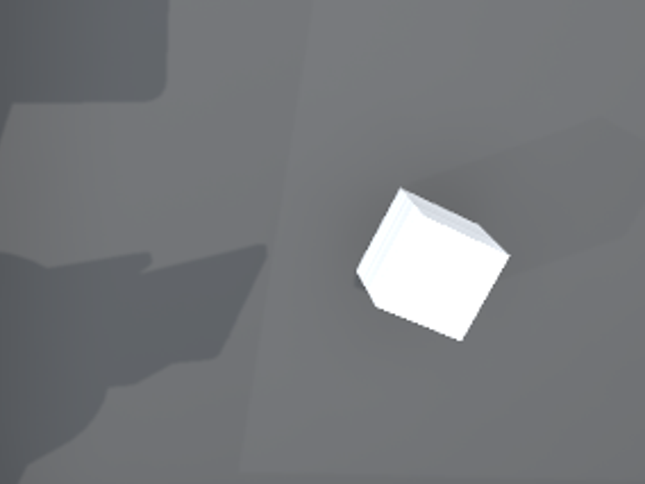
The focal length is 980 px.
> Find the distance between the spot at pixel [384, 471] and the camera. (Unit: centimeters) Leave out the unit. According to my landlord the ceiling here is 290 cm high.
35.9
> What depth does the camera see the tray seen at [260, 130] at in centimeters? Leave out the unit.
30.8
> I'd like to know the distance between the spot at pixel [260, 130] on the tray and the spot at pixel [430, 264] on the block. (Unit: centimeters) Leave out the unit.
6.7
